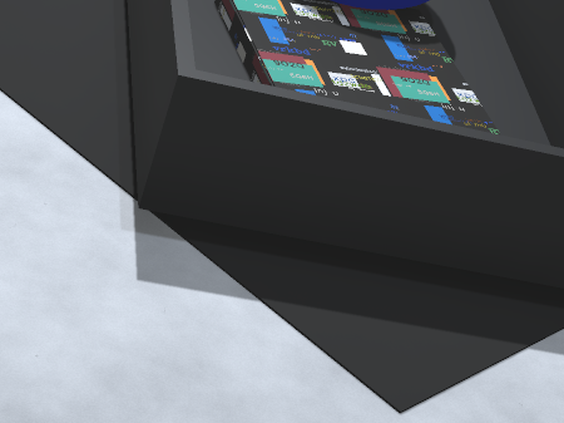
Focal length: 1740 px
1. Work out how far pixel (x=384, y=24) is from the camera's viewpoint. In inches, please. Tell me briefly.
Somewhere near 41.3 in.
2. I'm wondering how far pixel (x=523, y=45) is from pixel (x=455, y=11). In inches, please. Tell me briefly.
That's roughly 2.6 in.
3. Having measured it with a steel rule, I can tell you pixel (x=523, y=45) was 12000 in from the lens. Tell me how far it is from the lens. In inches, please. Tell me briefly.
About 42.9 in, going by the photo. Is 12000 in a typo?
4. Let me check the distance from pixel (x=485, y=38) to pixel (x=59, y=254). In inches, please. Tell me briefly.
Straight line: 16.6 in.
